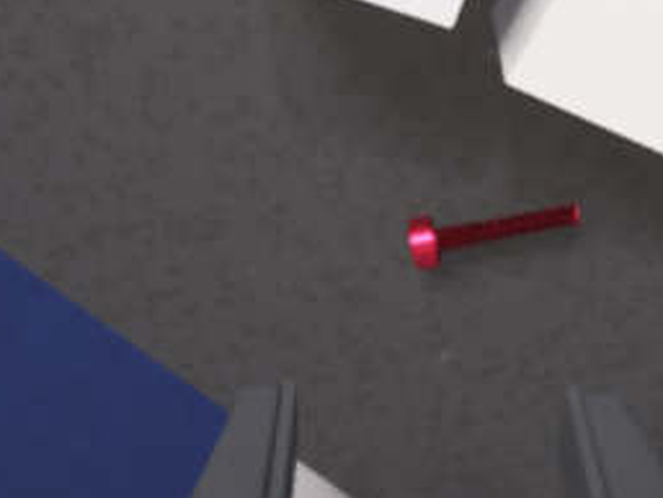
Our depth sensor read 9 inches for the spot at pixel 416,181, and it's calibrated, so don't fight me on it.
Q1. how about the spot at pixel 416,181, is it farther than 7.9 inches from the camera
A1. yes

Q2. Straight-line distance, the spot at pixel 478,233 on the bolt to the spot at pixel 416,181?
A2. It comes to 0.7 inches.

